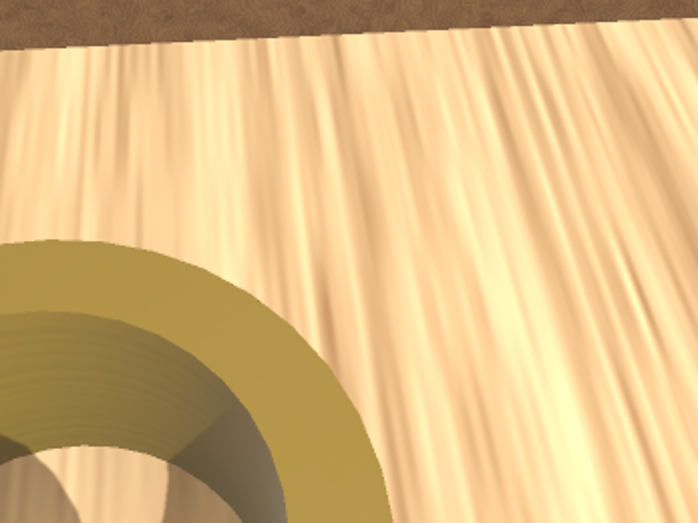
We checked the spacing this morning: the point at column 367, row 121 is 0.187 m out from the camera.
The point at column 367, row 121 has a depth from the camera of 0.187 m.
